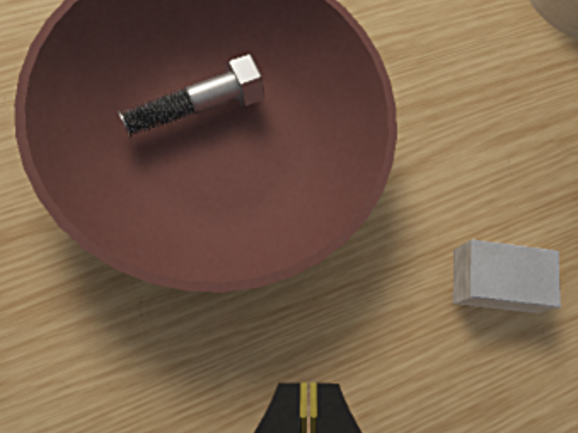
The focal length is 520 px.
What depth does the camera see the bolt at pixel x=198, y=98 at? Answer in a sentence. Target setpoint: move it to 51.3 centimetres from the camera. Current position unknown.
Seen from the camera, the bolt at pixel x=198, y=98 lies at a depth of 18.3 centimetres.
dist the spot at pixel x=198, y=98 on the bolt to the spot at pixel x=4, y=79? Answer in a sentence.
The distance from the spot at pixel x=198, y=98 on the bolt to the spot at pixel x=4, y=79 is 7.4 centimetres.
